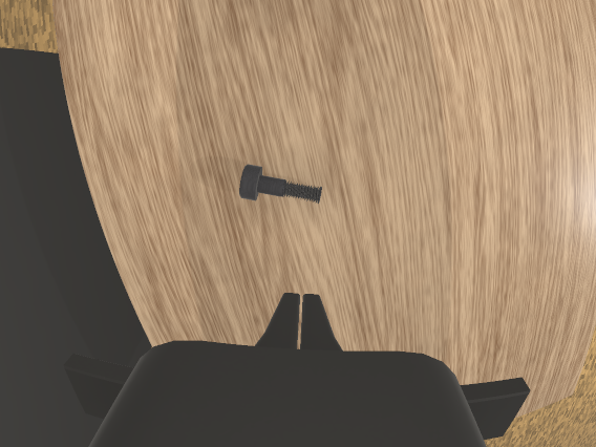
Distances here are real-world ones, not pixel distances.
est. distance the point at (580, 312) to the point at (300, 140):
430 mm
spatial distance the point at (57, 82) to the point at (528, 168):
890 mm
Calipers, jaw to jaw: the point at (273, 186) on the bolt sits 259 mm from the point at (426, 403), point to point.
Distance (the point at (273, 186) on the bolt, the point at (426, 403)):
259 mm
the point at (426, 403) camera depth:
42 mm
